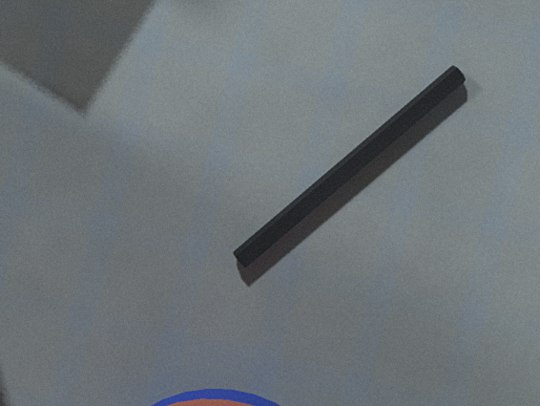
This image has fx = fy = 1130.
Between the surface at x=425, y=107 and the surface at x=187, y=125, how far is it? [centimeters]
5.5 centimetres

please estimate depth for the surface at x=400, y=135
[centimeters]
25.8 centimetres

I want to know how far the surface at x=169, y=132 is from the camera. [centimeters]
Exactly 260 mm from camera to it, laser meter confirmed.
26 centimetres

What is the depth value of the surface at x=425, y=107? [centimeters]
25.4 centimetres

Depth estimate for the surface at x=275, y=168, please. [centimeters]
25.9 centimetres

